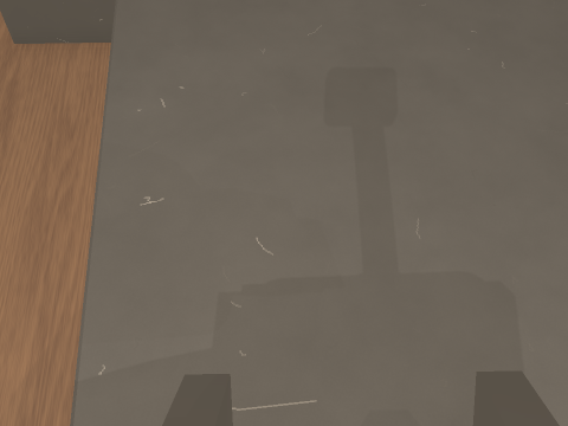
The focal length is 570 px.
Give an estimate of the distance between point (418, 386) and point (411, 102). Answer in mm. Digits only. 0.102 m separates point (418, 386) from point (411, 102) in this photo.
102
